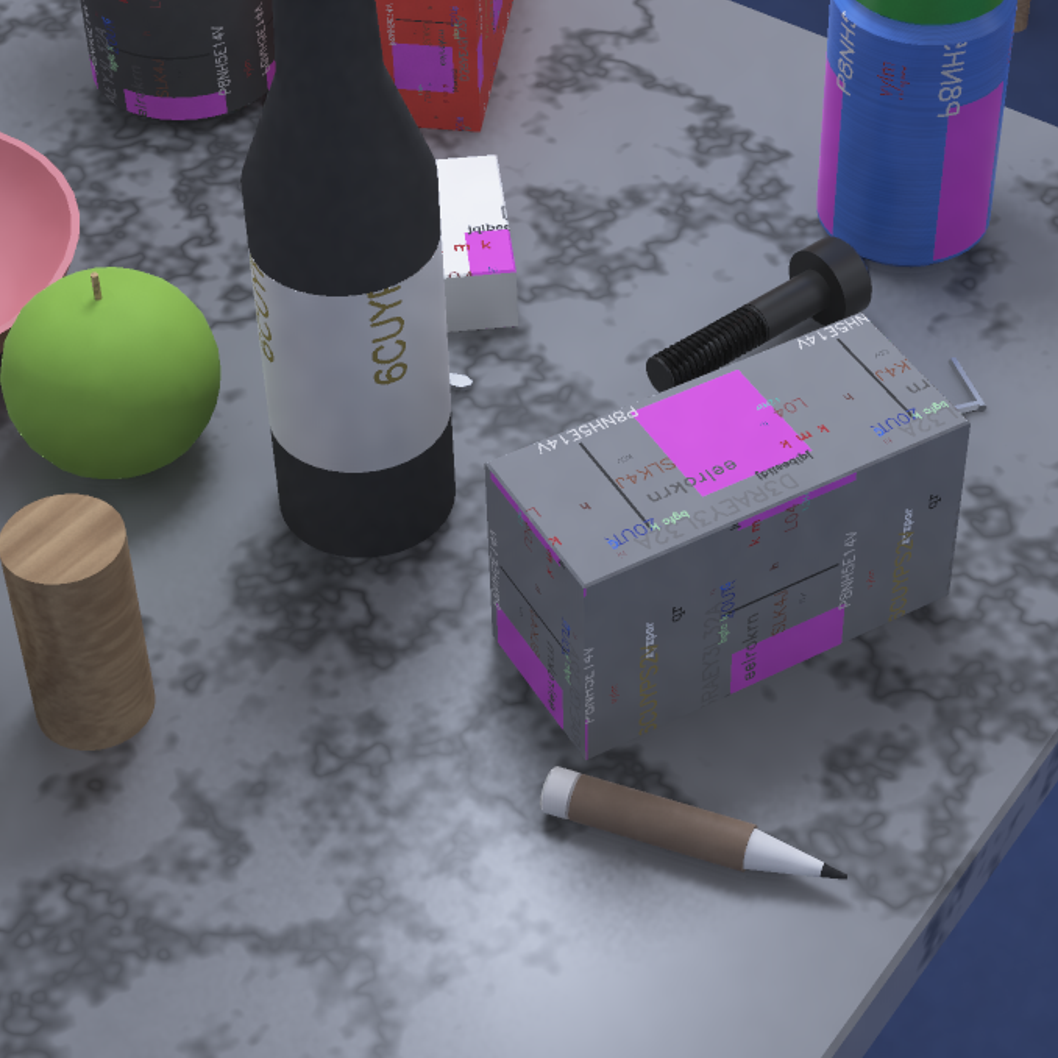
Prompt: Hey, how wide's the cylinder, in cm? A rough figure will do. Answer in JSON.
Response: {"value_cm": 4}

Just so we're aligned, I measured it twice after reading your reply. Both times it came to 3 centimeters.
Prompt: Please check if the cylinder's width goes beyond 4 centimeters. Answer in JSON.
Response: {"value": false}

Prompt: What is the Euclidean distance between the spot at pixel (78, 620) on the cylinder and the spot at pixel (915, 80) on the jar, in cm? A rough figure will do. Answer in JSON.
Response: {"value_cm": 29}

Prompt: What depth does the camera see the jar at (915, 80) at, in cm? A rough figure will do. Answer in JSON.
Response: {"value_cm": 79}

